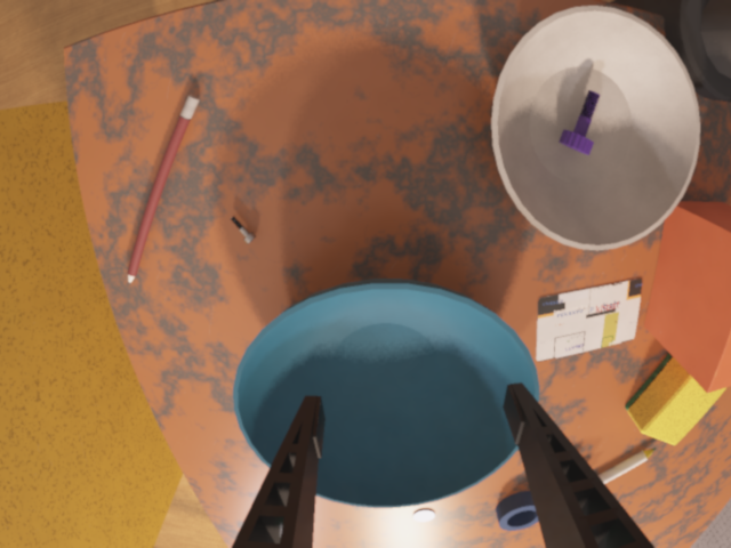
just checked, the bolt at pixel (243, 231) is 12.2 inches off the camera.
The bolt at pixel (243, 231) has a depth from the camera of 12.2 inches.
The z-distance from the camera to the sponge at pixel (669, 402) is 13 inches.
